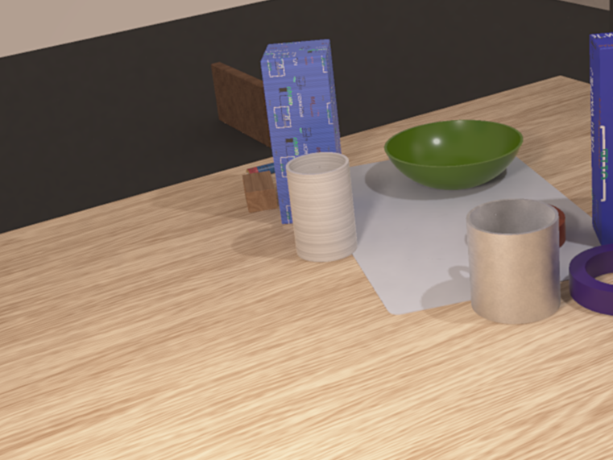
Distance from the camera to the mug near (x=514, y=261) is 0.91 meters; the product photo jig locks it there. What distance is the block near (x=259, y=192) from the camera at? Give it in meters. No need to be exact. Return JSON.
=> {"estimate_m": 1.22}
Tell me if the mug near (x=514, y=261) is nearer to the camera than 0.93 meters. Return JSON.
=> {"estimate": true}
